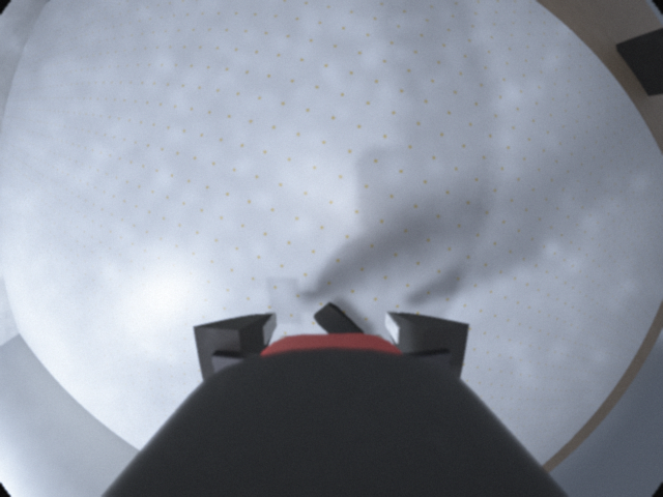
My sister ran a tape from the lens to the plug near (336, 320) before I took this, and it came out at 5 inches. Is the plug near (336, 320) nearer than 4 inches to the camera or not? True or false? false
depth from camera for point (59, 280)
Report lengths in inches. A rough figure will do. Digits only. 6
